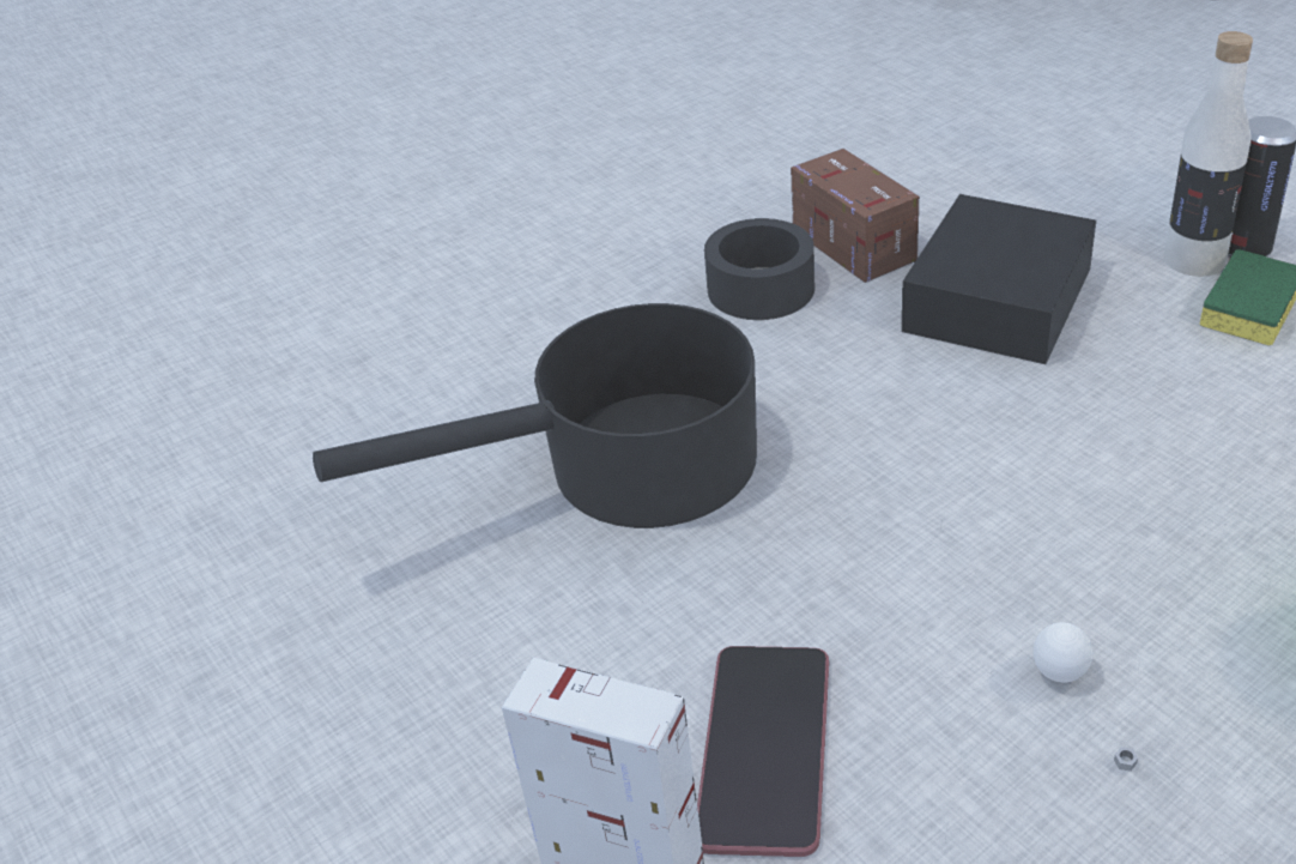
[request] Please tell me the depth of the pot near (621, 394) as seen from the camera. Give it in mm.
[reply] 1155 mm
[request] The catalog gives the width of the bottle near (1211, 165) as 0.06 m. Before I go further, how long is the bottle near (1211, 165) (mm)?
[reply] 244 mm
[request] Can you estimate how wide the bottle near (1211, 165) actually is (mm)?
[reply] 60 mm
